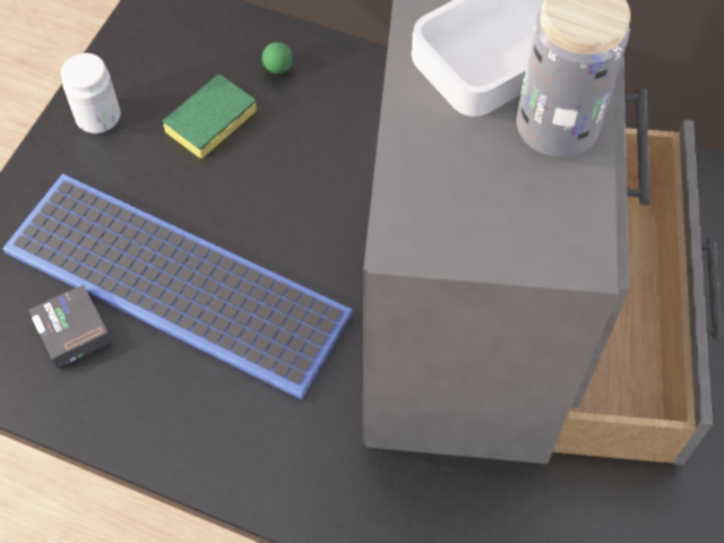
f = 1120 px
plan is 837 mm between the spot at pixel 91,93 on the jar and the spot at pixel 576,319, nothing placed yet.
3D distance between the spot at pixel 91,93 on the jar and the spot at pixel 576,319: 766 mm
